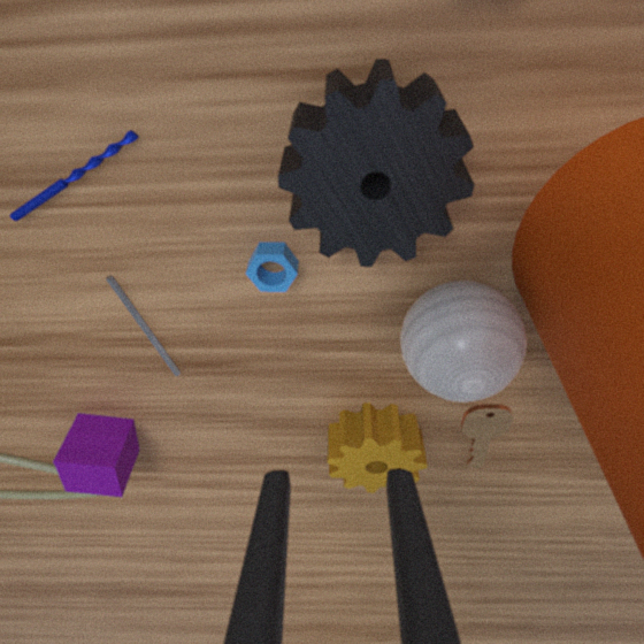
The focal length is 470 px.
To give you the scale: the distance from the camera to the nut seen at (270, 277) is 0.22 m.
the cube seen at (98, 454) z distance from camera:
0.28 m
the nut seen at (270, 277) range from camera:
0.22 m
